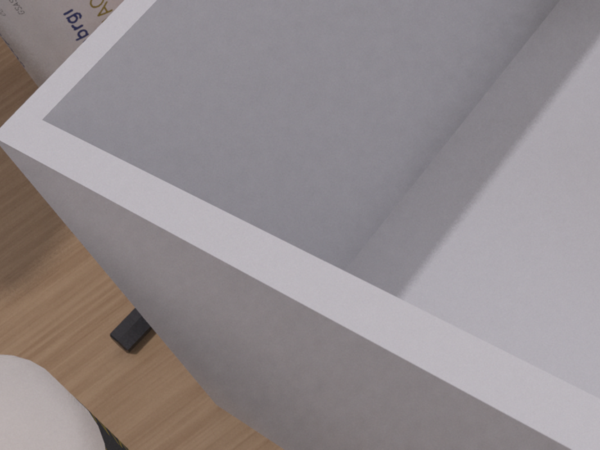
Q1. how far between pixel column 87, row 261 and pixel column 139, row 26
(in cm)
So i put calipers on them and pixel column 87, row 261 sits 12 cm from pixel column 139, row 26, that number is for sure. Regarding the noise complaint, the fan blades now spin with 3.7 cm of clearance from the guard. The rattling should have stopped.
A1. 12 cm

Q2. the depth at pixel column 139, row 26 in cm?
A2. 19 cm

